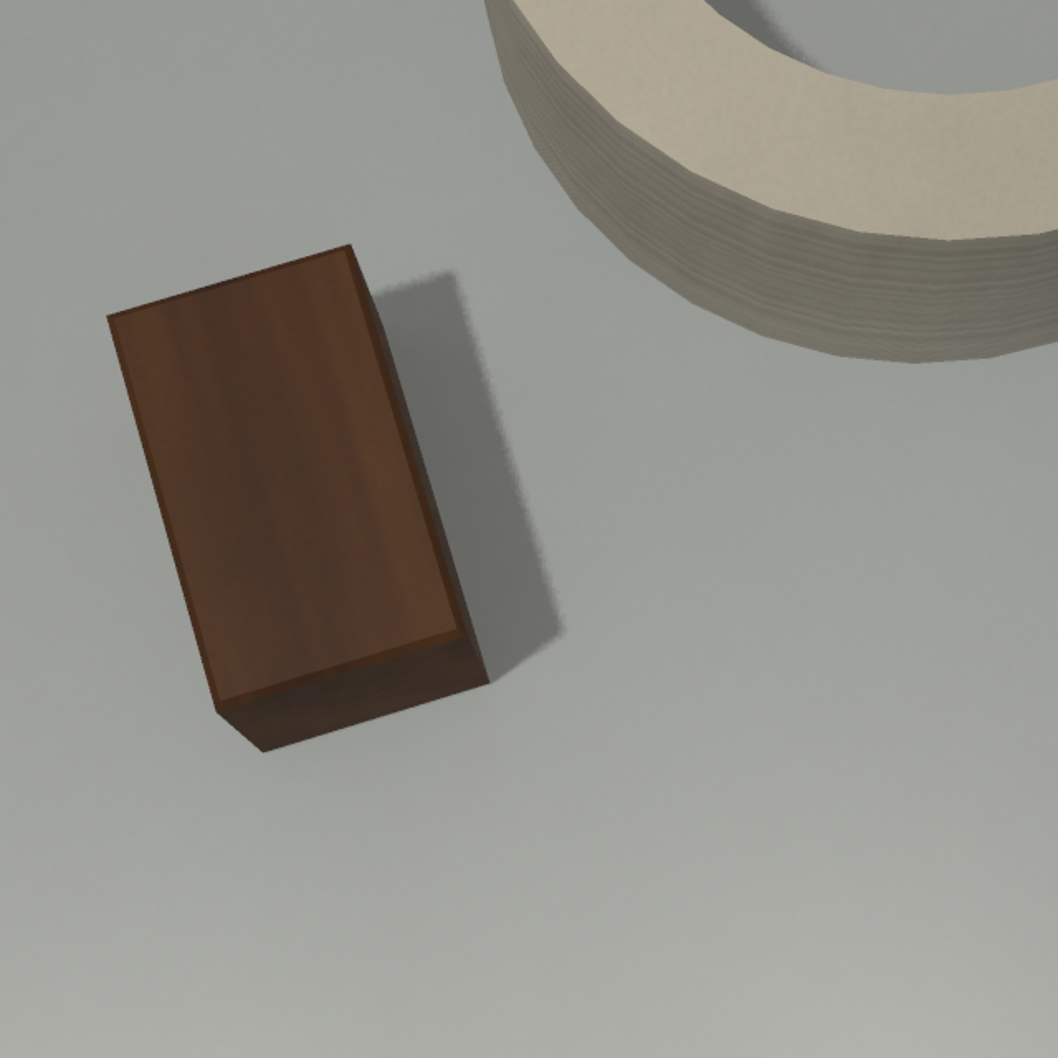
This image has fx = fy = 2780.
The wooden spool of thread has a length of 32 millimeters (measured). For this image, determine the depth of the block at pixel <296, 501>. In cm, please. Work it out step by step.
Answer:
Real span ≈ 5.3 cm
Edge pixels: (229, 280), (359, 721)
Span in pixels = √((359 - 229)² + (721 - 280)²) = 460 px
Depth = focal length · real span / span in pixels = 2780 · 5.3 / 460 = 32.0 cm
